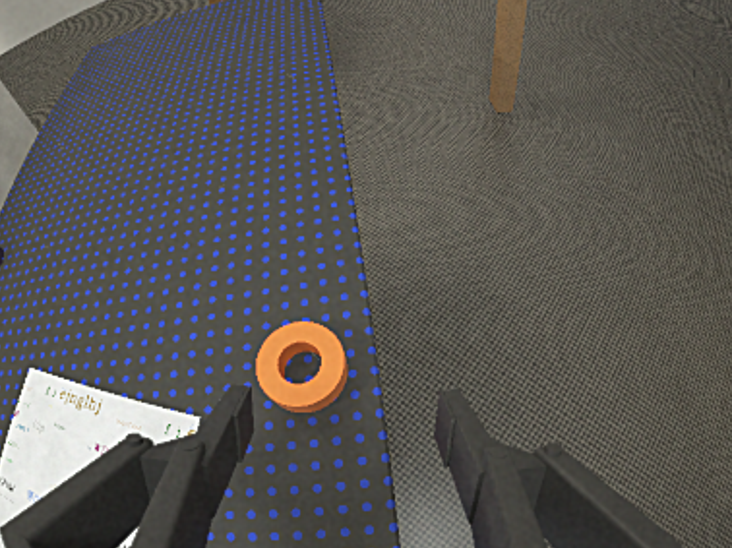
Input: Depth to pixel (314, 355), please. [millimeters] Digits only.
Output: 320
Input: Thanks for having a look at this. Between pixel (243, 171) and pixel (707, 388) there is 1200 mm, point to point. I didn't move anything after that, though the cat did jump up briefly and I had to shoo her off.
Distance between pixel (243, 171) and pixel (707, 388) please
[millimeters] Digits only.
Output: 1200
